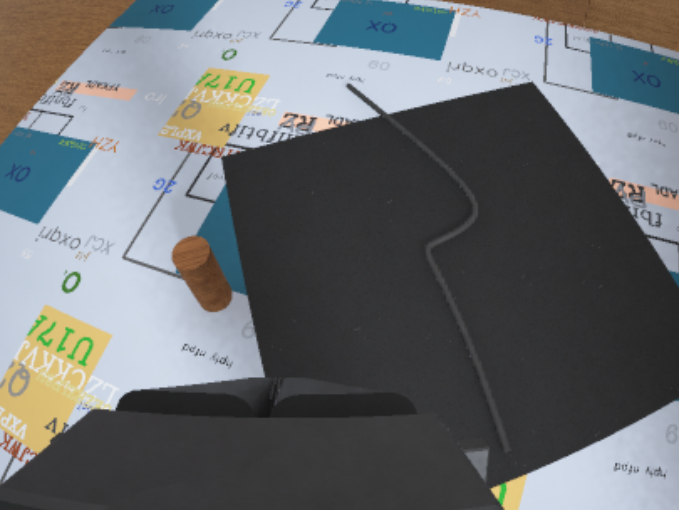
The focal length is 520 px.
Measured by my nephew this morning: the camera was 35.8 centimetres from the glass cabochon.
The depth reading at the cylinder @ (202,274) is 39.6 centimetres.
